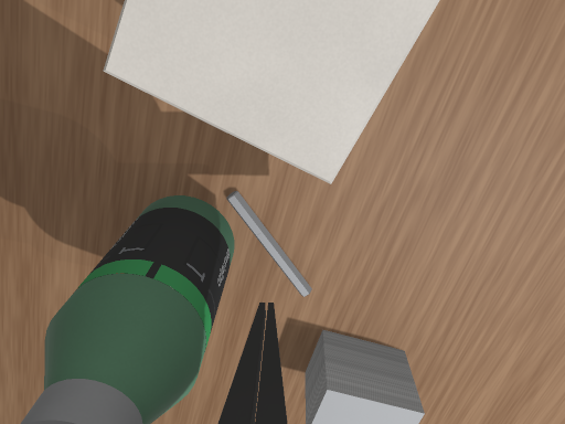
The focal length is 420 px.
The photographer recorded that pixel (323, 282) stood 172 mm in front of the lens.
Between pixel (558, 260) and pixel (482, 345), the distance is 48 mm.
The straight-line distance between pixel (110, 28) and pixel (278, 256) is 98 mm.
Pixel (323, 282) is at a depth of 172 mm.
